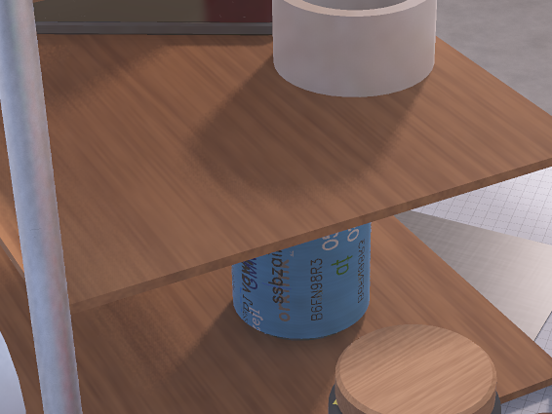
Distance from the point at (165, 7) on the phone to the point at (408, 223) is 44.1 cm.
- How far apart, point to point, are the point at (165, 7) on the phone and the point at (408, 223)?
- 44.1 cm
